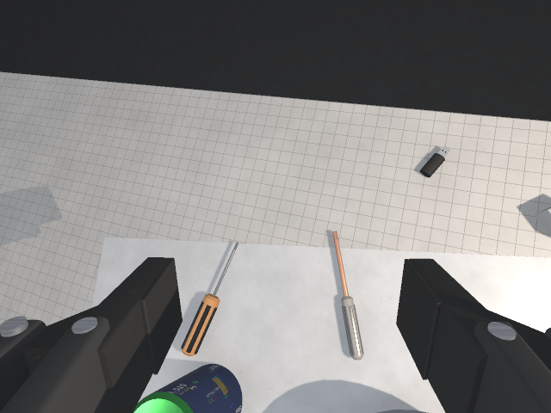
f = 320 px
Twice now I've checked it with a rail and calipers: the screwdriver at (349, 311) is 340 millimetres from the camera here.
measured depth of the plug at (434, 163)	354 millimetres
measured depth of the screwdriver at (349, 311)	340 millimetres
